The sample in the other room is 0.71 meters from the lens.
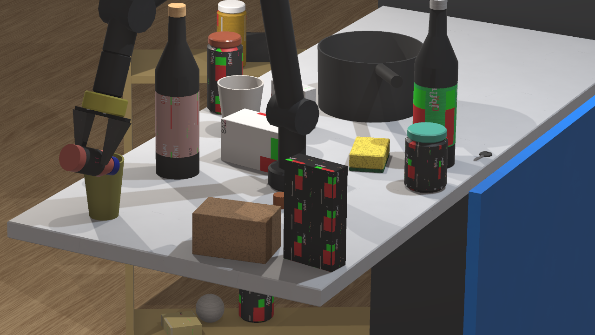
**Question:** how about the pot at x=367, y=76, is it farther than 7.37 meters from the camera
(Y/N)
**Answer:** N

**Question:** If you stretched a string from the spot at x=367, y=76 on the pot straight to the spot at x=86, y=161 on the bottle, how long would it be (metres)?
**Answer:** 0.84 meters

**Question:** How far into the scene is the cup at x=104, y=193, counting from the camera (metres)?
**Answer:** 4.14 meters

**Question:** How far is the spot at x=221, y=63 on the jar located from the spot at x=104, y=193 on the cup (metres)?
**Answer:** 0.57 meters

